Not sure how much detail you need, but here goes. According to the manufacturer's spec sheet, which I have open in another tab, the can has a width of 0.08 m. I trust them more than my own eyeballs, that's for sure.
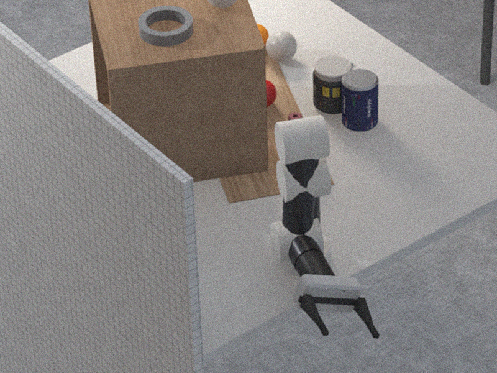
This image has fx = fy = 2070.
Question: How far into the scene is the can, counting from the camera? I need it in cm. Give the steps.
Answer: Actual span = 8.0 cm (from the question)
Opposite edges: (341, 100), (378, 100)
Span in pixels = 378 - 341 = 37 px
Depth = focal length * actual span / span in pixels = 2070 * 8.0 / 37 = 447.6 cm
